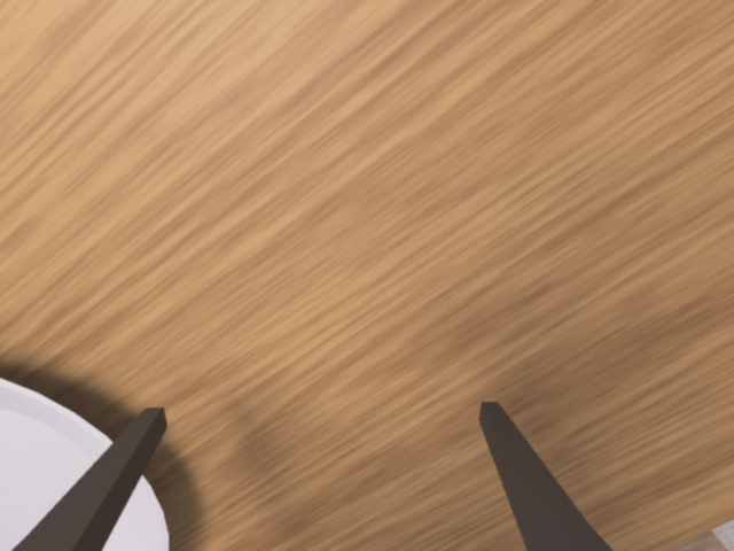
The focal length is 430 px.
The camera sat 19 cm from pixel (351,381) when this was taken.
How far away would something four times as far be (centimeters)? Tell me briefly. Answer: That would be 76 cm.
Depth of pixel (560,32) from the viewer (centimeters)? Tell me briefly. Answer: The camera is separated from pixel (560,32) by 14.2 cm.
